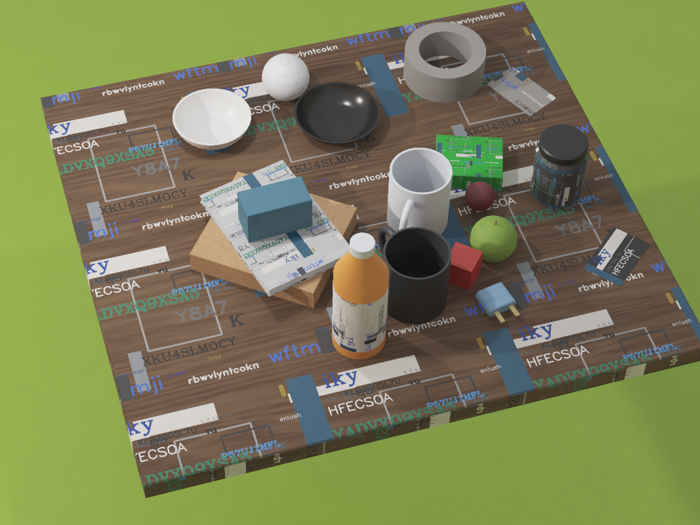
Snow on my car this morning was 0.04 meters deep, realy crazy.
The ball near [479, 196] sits 2.23 meters from the camera.
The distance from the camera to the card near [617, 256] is 2.22 meters.
